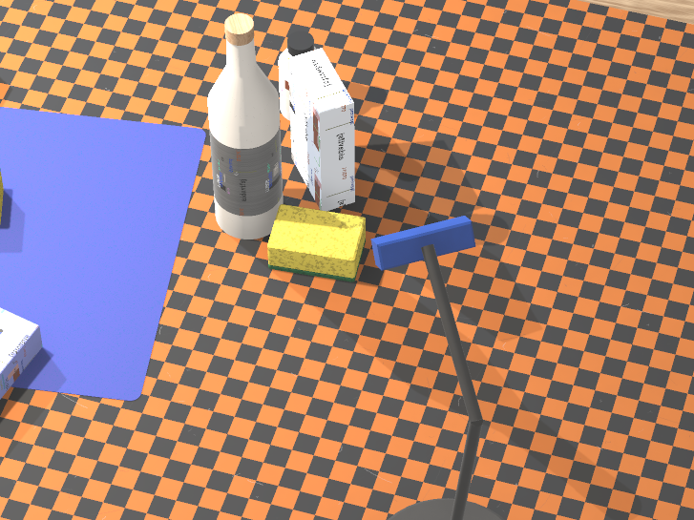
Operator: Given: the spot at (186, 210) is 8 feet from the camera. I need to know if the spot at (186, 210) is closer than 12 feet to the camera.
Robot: yes
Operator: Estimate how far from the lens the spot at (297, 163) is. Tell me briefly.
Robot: Depth: 8 feet.
